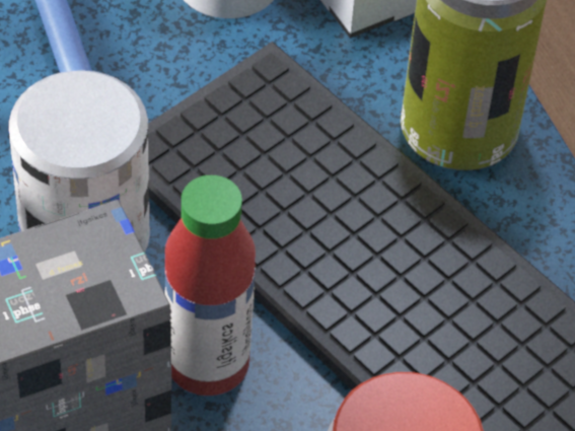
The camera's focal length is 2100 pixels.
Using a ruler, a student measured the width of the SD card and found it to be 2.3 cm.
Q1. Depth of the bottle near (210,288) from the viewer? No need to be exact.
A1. ~106 cm.

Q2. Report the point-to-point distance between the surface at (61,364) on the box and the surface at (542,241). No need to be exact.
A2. ~35 cm.

